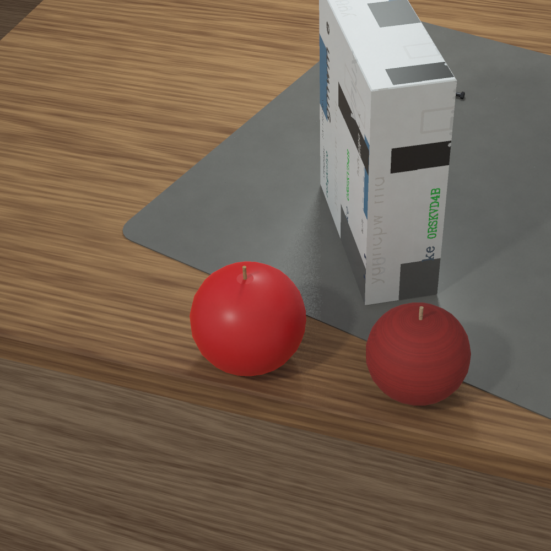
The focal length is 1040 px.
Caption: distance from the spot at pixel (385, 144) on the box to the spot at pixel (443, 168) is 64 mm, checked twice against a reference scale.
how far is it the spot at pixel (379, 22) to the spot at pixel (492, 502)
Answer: ~1592 mm
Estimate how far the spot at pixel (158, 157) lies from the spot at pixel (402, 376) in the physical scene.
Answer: ~482 mm
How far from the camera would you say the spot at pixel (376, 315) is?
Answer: ~1005 mm
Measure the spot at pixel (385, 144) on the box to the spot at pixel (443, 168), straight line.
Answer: 64 mm
